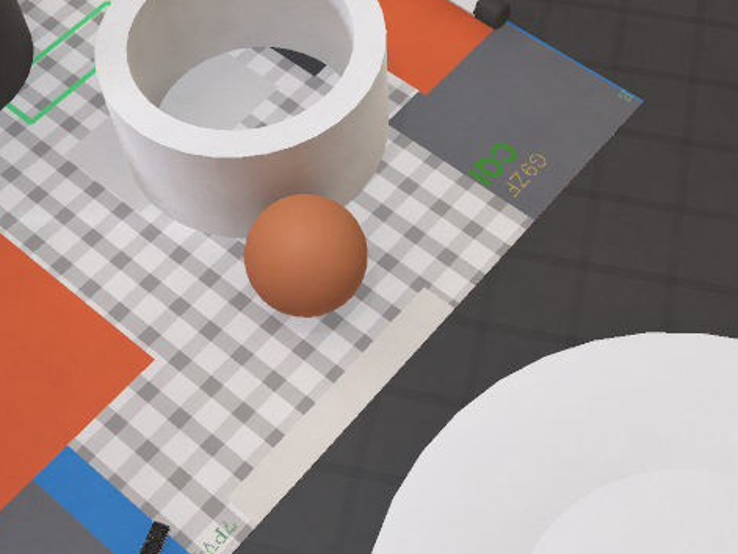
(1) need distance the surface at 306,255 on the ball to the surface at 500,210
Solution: Approximately 0.08 metres
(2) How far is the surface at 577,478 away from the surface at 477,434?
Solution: Approximately 0.03 metres
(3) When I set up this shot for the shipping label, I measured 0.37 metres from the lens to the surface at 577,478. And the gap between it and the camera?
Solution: 0.37 metres
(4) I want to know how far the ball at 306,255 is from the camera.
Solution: Approximately 0.38 metres
